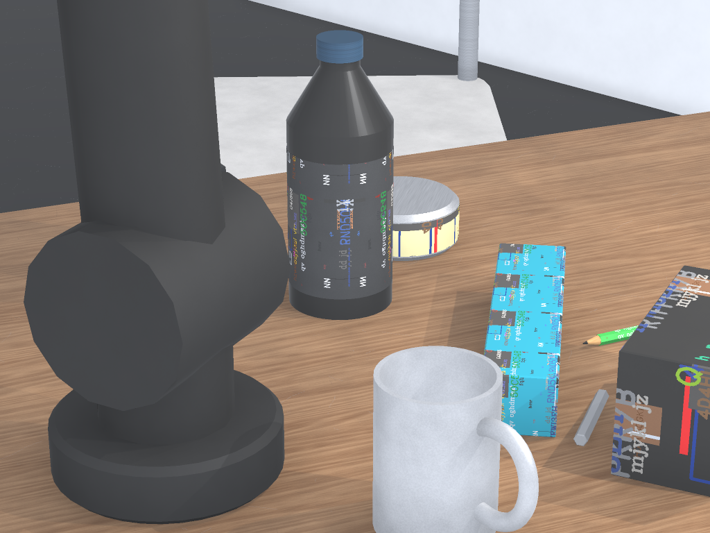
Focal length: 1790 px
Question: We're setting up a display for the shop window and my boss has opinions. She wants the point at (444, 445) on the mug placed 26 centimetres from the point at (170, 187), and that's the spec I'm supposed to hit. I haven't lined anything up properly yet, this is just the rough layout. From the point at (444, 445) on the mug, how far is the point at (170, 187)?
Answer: 18.9 centimetres

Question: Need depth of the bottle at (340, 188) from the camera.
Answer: 114.4 centimetres

